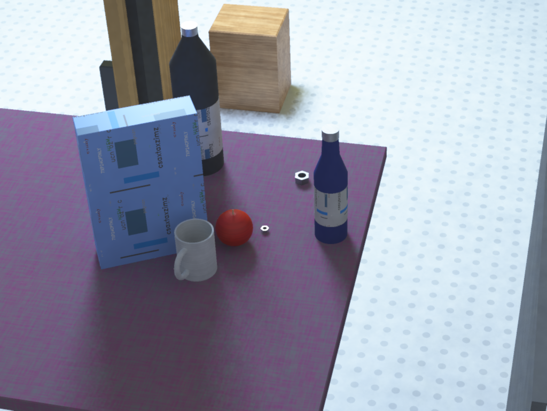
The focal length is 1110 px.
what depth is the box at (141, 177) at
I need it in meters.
1.88
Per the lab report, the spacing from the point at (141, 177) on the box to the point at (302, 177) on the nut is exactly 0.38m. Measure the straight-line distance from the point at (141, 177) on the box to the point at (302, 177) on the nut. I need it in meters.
0.38
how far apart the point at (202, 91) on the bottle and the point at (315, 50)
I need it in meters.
2.08
